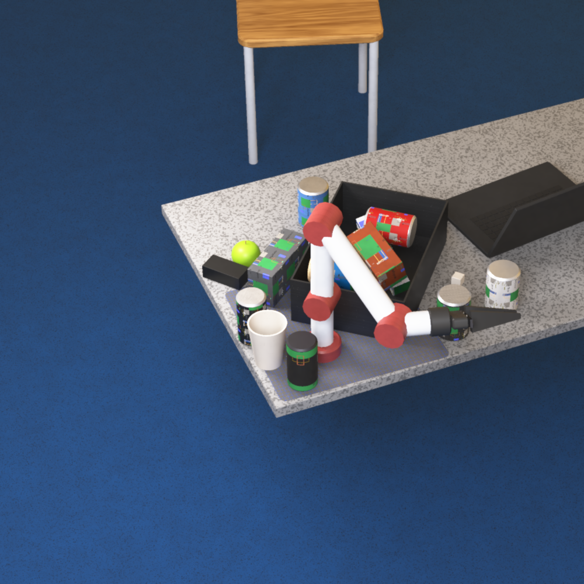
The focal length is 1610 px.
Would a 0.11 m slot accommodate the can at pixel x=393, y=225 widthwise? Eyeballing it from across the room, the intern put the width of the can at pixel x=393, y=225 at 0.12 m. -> yes
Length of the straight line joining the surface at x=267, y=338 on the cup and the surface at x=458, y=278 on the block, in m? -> 0.52 m
